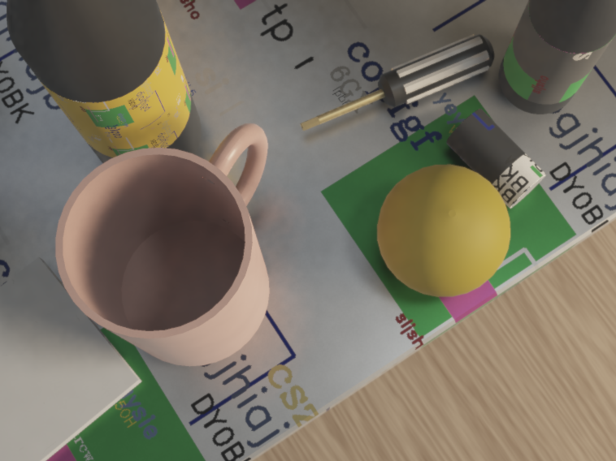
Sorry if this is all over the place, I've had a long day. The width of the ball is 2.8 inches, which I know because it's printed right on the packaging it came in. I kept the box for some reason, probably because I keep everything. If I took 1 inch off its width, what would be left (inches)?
1.8
